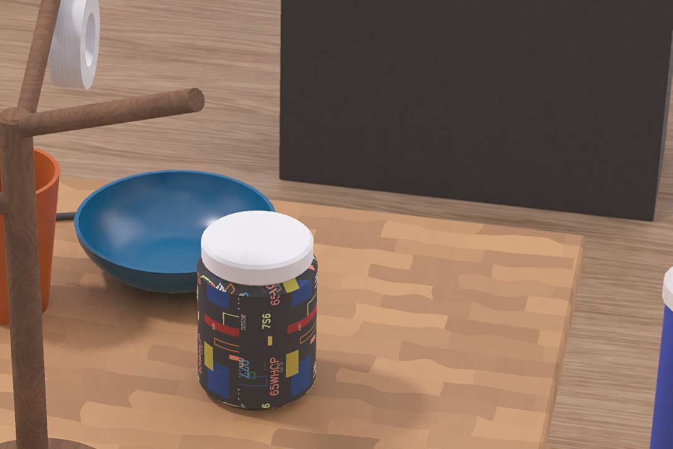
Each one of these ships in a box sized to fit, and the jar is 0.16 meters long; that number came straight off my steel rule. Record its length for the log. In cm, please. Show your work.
True size = 16.0 cm (from the question)
Answer: 16.0 cm
